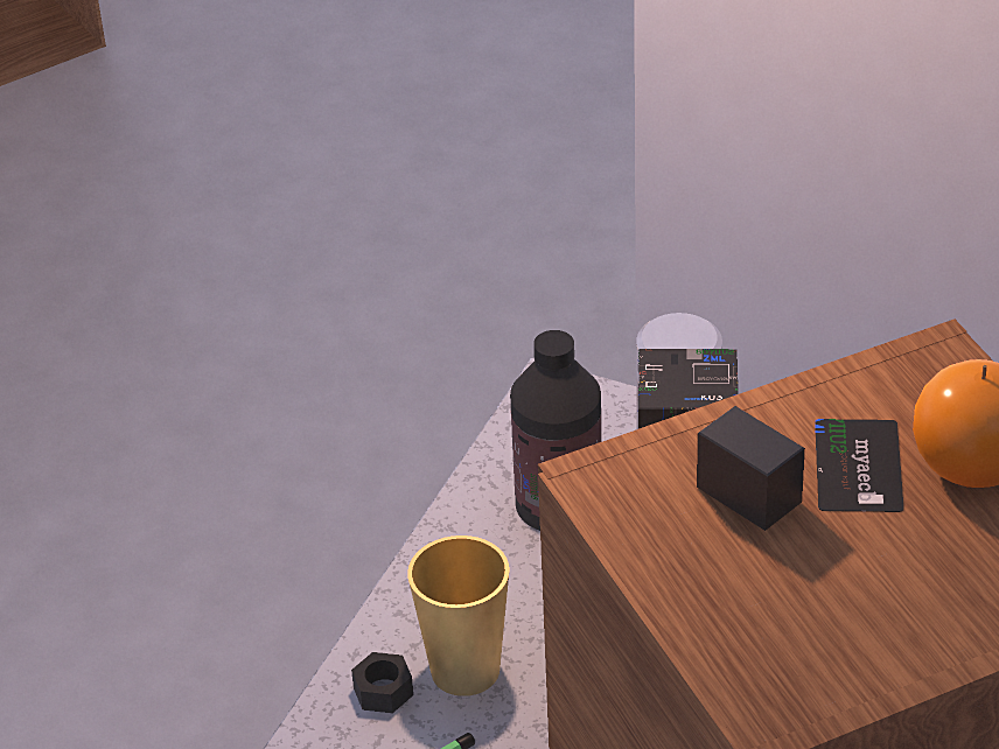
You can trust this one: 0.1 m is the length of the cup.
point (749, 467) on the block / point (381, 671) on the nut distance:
0.4 m
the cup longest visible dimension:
0.1 m
